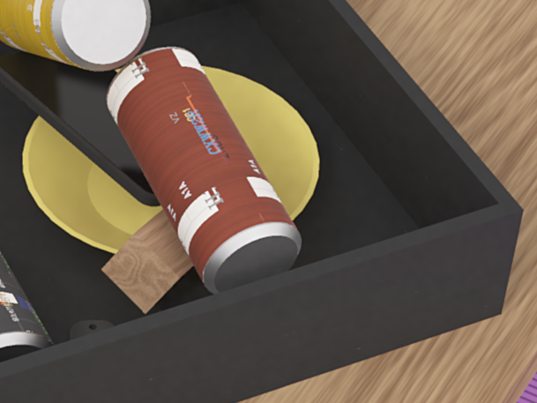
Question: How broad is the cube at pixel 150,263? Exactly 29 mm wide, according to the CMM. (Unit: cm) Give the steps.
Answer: Real size: about 2.9 cm (your figure)
So the width is 2.9 cm.
